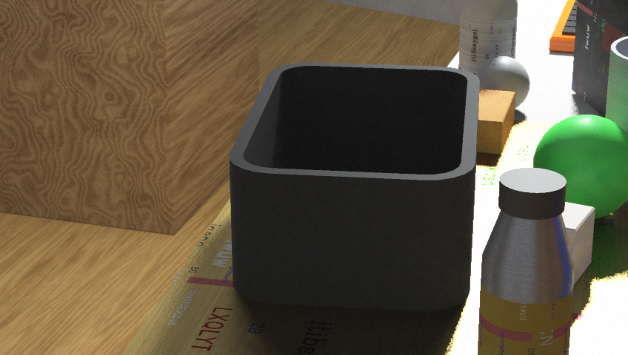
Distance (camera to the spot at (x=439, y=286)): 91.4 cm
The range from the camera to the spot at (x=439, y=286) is 91.4 cm.
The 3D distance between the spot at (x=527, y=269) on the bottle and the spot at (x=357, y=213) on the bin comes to 18.4 cm.
